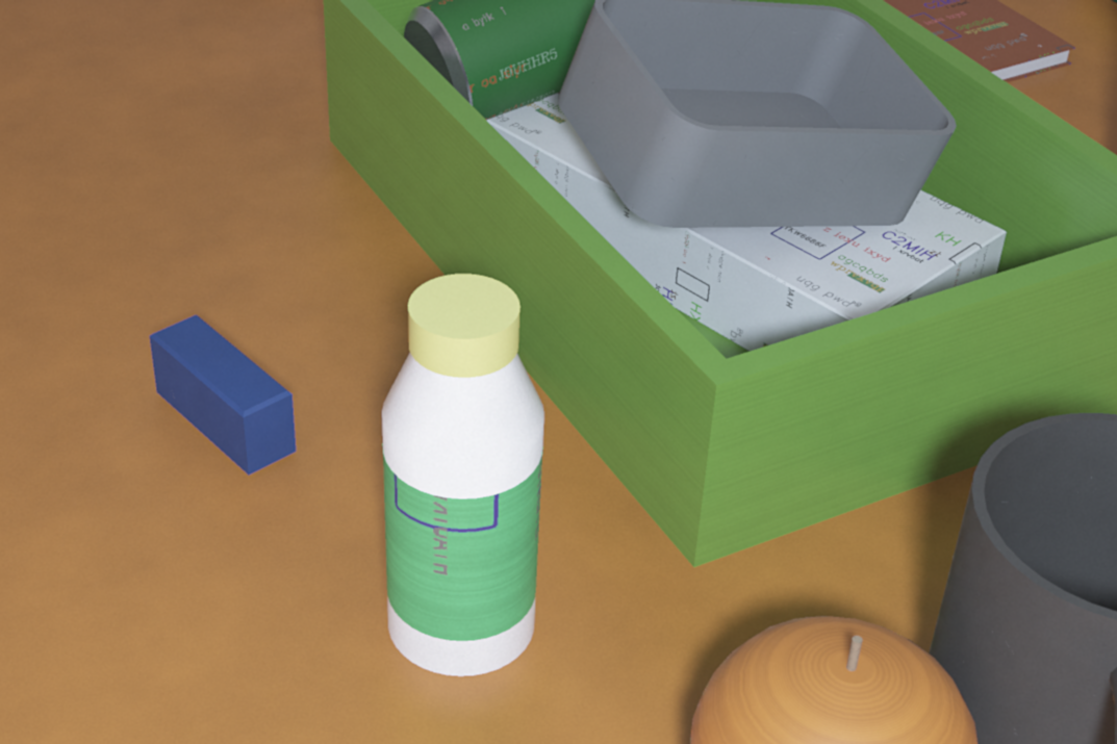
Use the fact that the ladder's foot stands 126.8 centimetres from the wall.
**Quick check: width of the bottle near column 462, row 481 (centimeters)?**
4.4 centimetres

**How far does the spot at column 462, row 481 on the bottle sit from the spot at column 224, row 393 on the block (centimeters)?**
13.8 centimetres

